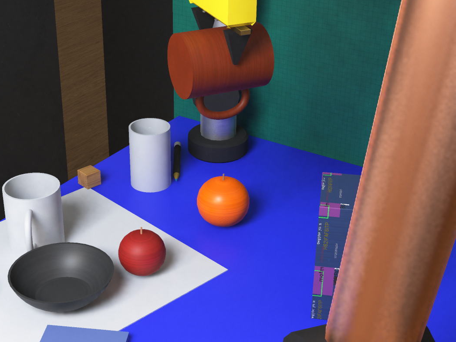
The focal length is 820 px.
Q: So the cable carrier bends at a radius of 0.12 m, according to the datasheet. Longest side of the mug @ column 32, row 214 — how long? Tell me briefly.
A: The overall length of the mug @ column 32, row 214 works out to 0.112 m.
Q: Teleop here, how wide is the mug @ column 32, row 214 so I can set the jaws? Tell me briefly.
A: In reality, the mug @ column 32, row 214 is 0.078 m wide.
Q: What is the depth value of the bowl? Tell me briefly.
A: The z-distance from the camera to the bowl is 1.119 m.
